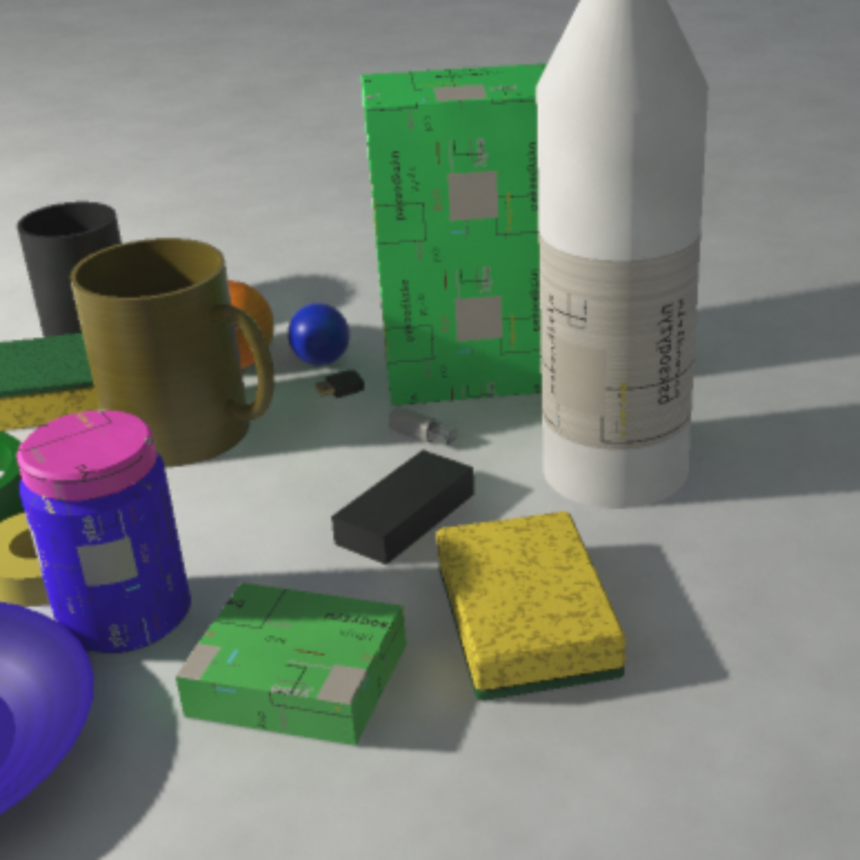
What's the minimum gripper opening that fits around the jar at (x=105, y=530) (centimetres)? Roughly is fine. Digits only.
7

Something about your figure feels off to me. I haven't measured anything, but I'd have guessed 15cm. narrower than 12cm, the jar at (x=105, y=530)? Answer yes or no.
yes

